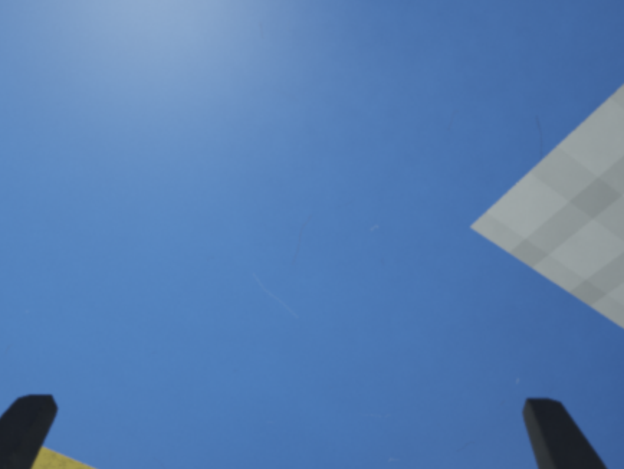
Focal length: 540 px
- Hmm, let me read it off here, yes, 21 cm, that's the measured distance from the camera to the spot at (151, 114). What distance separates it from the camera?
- 21 cm
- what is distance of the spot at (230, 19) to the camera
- 18.6 cm
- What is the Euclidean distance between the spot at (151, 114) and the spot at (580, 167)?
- 16.7 cm
